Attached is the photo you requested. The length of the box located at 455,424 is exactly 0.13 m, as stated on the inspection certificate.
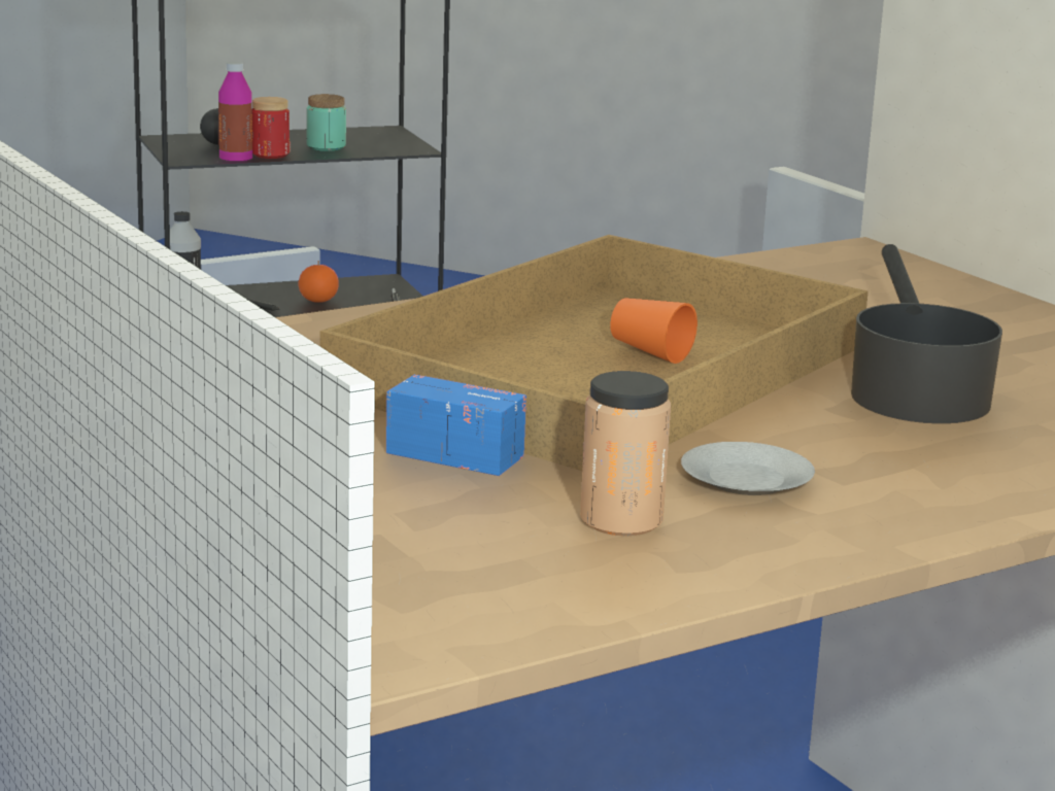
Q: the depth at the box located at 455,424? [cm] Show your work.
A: True span ~ 13.0 cm (from the question)
Edges: (387, 412), (524, 437)
Apparent span = sqrt((524 - 387)**2 + (437 - 412)**2) = 139 px
Focal length ~ 1930 px
Depth = focal length * true span / apparent span = 1930 * 13.0 / 139 = 180.5 cm
